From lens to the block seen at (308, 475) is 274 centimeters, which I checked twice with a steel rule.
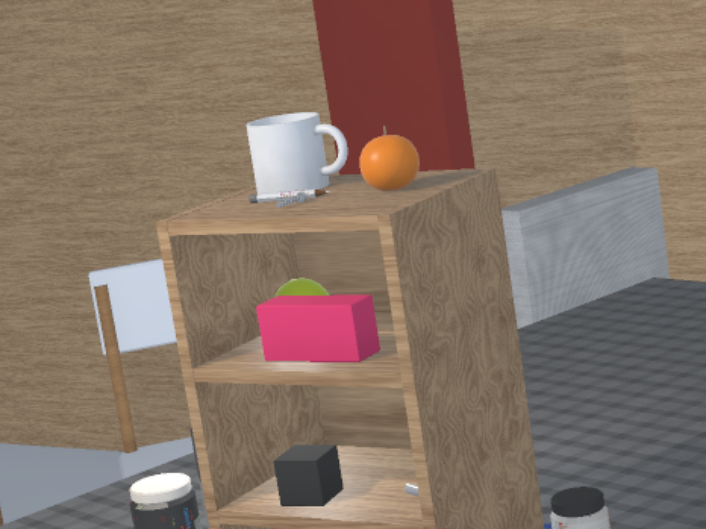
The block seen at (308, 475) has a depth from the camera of 274 centimeters.
